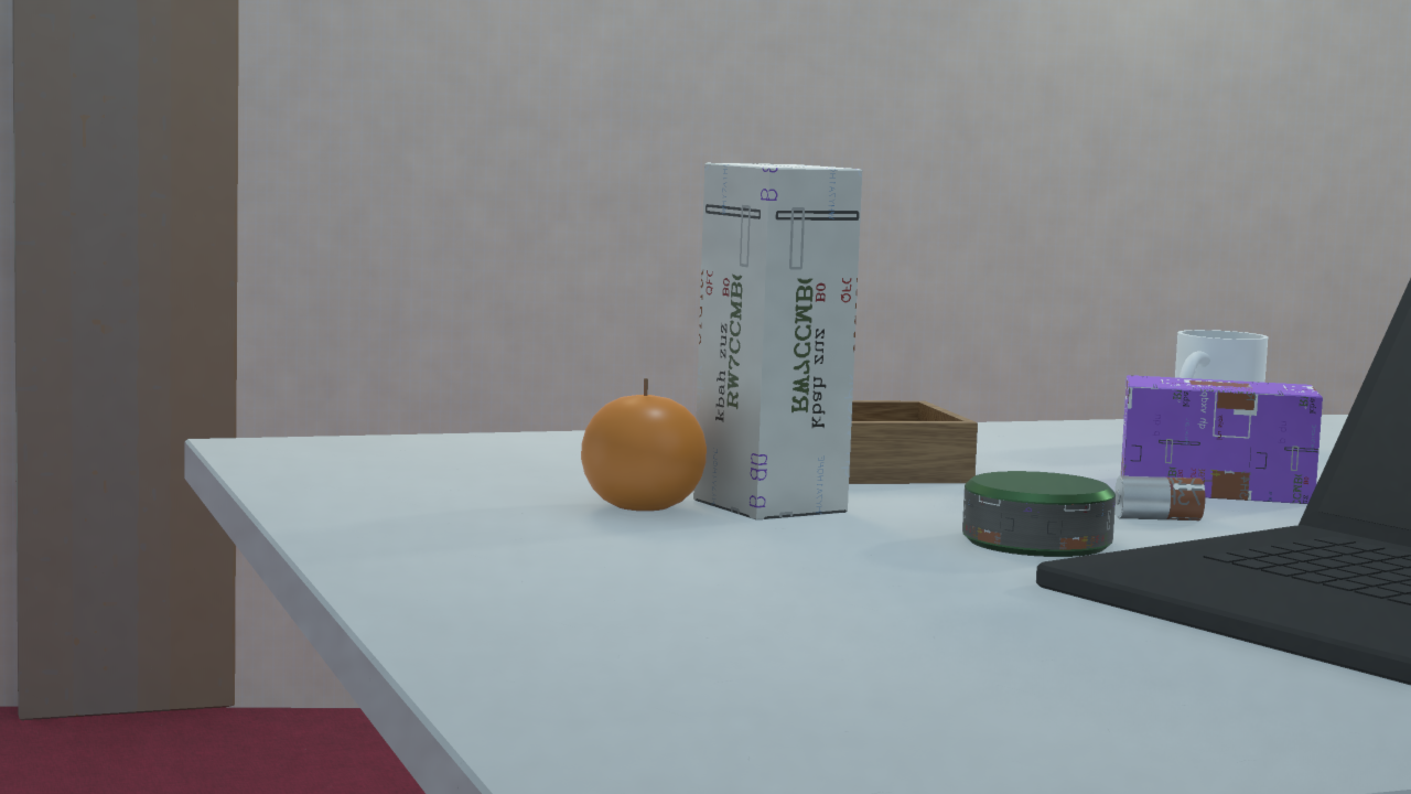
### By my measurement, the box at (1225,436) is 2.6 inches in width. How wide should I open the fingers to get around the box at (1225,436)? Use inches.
2.6 inches

